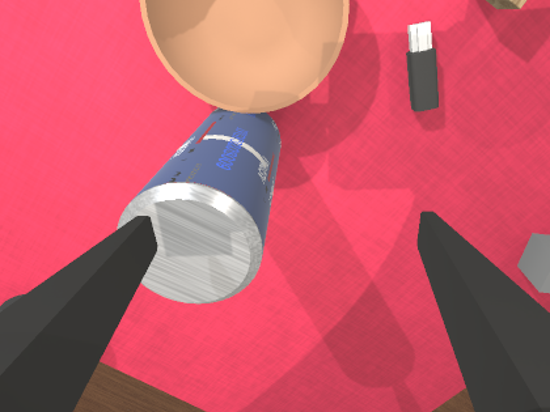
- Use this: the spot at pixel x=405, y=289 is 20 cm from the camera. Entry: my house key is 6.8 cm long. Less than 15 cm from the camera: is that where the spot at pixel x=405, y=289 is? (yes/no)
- no
